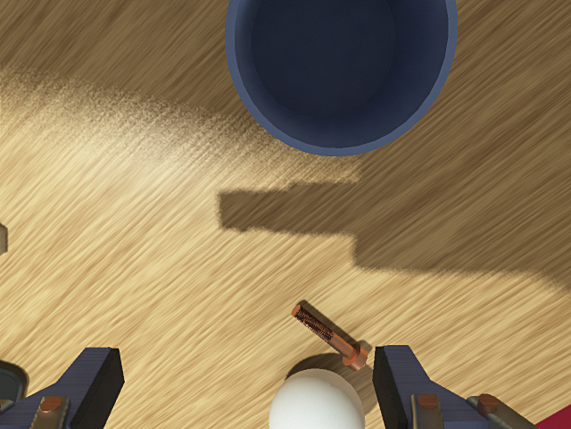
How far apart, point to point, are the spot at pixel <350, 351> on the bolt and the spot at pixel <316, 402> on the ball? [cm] 3.9
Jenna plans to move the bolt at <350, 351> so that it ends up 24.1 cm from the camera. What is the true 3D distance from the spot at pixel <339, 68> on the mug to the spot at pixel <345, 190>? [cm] 6.4
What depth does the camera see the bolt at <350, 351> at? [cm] 25.9
